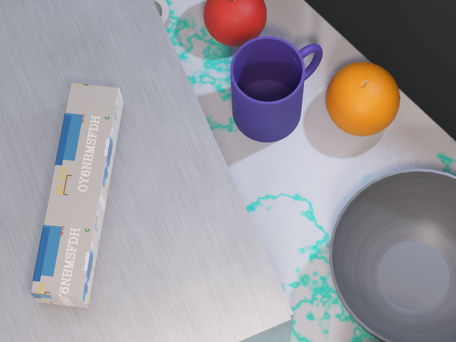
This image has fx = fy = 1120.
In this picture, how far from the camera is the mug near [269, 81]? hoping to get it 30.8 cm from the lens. 131.5 cm
